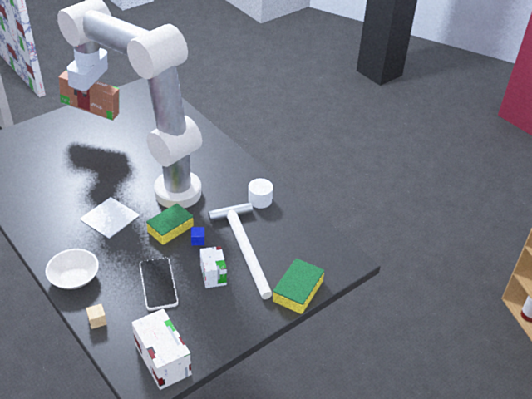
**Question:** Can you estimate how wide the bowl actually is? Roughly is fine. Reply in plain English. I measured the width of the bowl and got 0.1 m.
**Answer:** Width-wise, the bowl comes in at 0.1 m.

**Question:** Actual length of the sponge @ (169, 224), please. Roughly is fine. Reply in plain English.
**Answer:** Along its longest axis, the sponge @ (169, 224) measures 0.1 m.

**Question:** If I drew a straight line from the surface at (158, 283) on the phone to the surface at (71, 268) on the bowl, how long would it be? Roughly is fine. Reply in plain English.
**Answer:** Between the surface at (158, 283) on the phone and the surface at (71, 268) on the bowl, the distance is 0.2 m.

